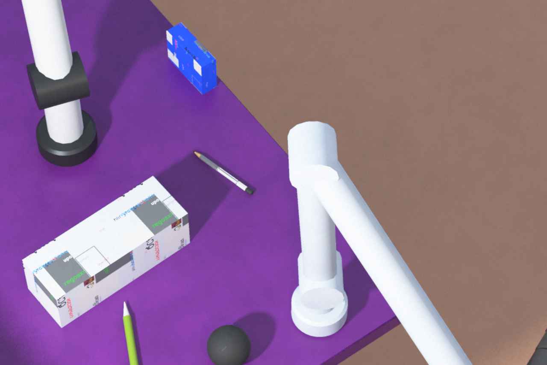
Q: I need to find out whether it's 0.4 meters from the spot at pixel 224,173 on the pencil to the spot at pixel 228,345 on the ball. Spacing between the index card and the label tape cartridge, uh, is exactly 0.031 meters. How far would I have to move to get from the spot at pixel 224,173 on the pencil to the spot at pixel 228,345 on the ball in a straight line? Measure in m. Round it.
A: 0.3
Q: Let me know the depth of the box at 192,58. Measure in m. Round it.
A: 2.5
